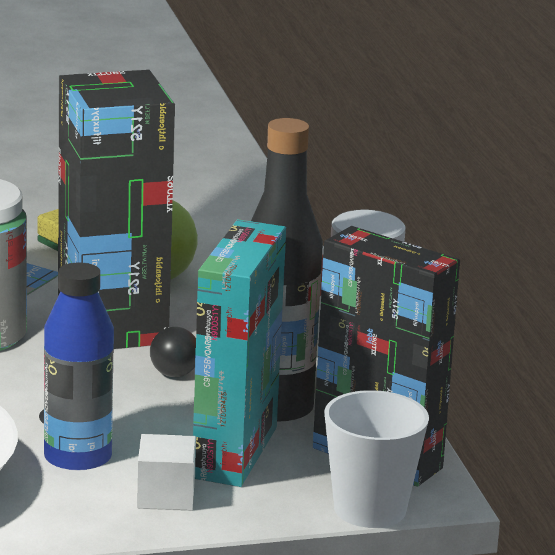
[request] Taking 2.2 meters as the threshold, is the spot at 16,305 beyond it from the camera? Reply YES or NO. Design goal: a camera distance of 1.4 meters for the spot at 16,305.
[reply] NO
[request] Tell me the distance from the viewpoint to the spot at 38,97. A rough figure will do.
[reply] 2.4 meters
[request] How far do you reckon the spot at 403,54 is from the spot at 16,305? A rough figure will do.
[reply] 3 meters
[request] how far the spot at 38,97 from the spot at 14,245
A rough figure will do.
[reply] 0.6 meters
